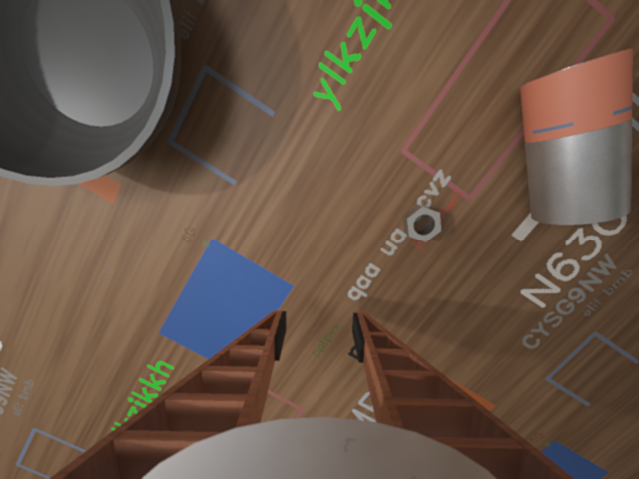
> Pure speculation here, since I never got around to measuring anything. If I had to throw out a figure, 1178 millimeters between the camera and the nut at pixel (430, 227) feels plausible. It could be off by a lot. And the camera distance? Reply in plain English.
The nut at pixel (430, 227) has a depth from the camera of 140 millimeters.
